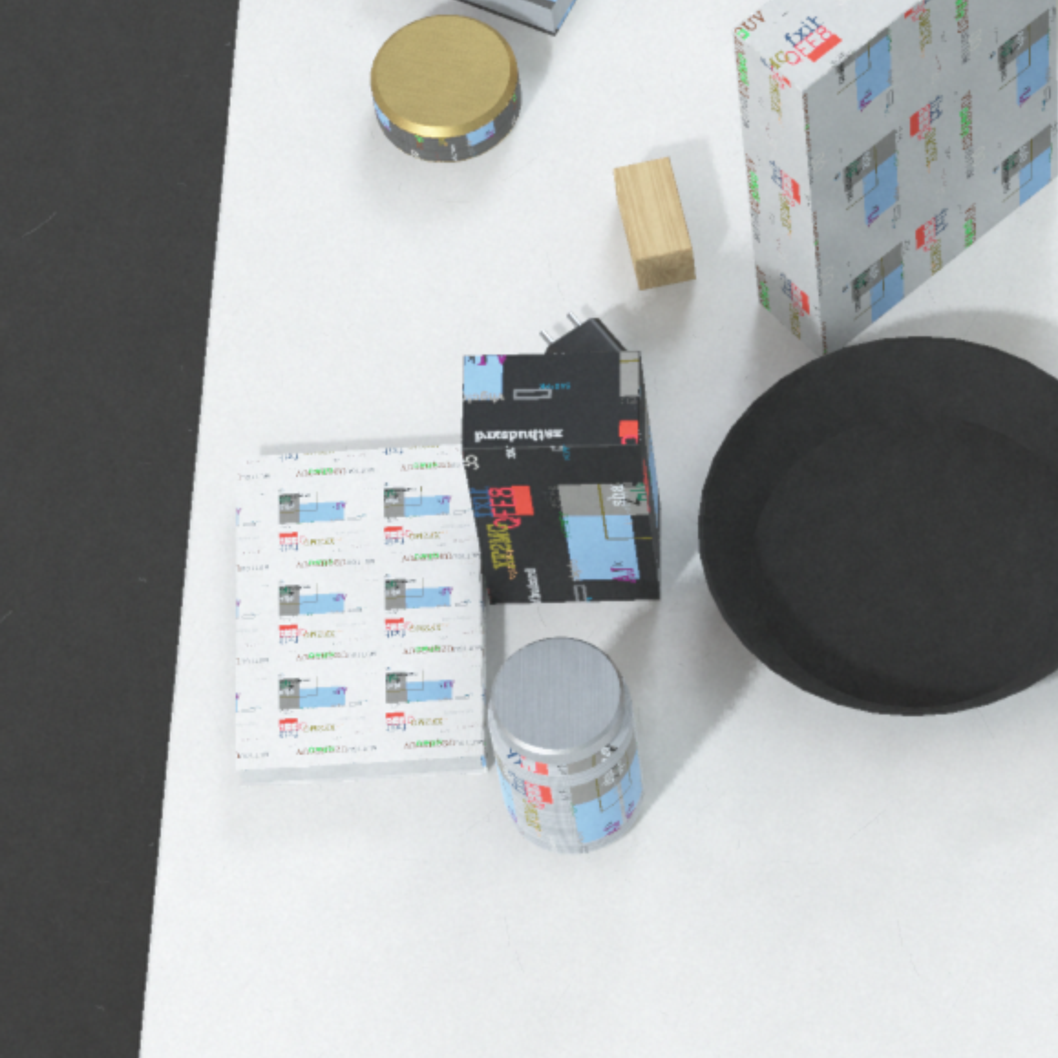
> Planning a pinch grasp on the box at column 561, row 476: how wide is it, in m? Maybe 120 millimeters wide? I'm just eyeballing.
About 0.1 meters across.
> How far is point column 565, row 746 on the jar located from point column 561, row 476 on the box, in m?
My estimate is 0.15 meters.
